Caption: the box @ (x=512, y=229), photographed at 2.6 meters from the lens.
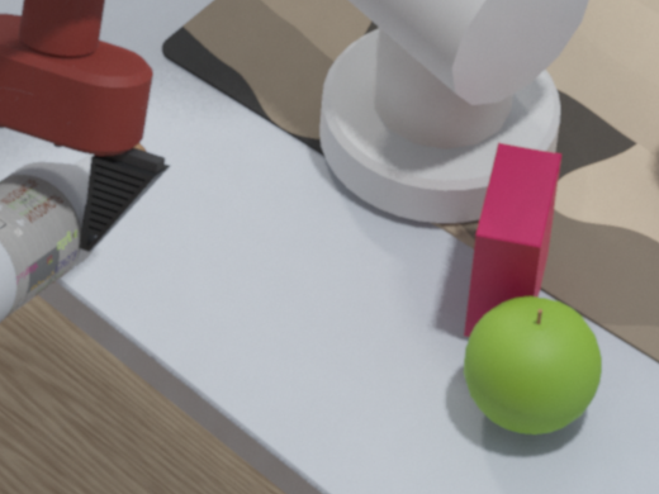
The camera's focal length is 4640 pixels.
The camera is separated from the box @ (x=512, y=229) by 2.6 meters.
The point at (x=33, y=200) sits 2.49 meters from the camera.
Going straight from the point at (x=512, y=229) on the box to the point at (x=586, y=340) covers 0.07 meters.
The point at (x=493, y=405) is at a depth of 2.58 meters.
